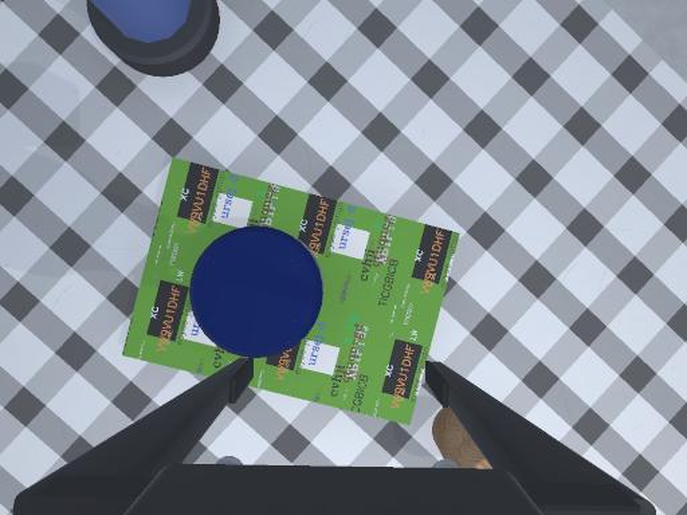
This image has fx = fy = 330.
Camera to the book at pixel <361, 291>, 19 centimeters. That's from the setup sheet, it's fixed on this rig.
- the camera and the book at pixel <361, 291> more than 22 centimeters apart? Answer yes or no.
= no
